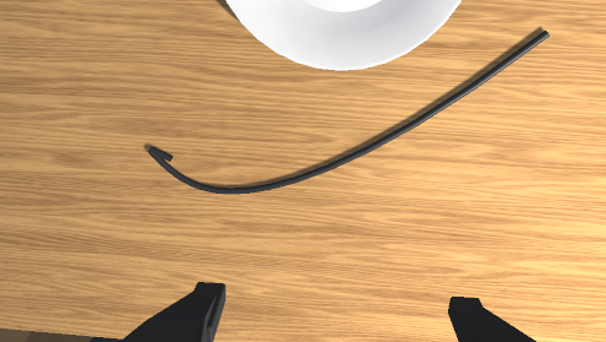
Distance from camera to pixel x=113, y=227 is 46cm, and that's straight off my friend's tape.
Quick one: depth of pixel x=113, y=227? 46cm
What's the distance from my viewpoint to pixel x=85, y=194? 45cm
